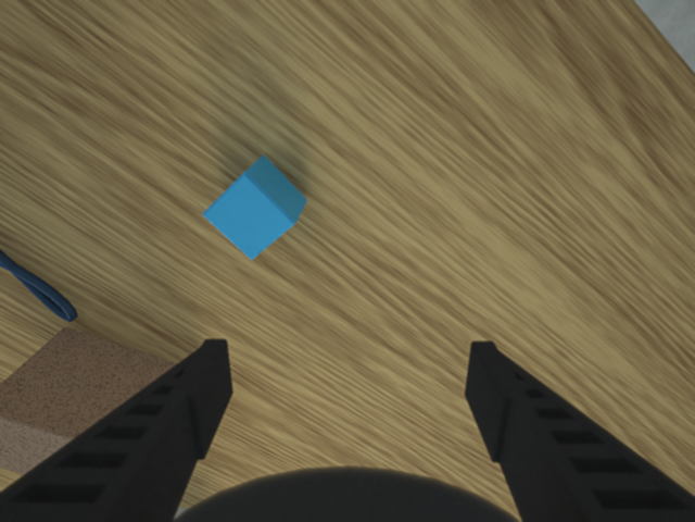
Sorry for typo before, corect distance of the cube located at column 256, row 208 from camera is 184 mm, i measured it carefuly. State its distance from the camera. The stated value is 184 mm.
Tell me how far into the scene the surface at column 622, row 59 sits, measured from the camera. That's 170 mm.
